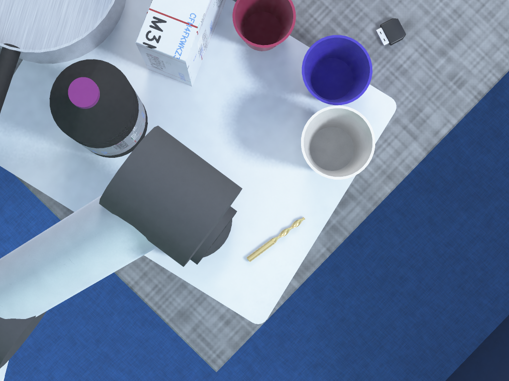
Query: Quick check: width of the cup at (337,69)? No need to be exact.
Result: It's about 8 cm across.
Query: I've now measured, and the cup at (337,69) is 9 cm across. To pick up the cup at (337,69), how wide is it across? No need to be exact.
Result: Using the given value, 9 cm.
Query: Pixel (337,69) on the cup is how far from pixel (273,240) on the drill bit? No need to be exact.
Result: I get 24 cm.
